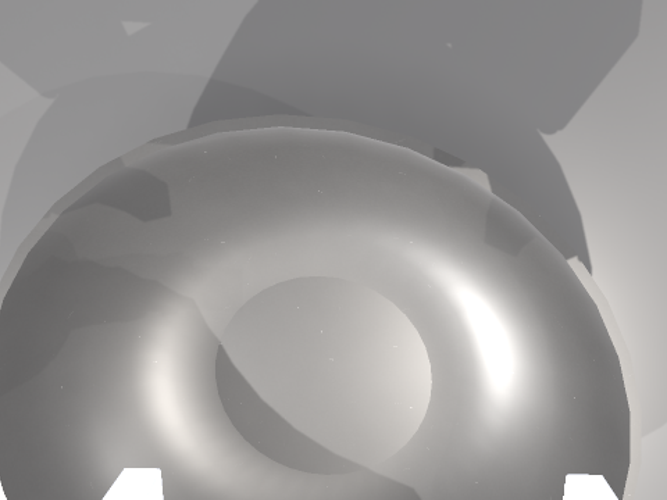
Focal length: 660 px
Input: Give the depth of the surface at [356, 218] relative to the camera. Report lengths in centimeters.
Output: 21
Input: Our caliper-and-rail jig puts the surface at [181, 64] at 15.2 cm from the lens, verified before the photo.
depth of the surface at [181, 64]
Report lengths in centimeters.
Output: 15.2
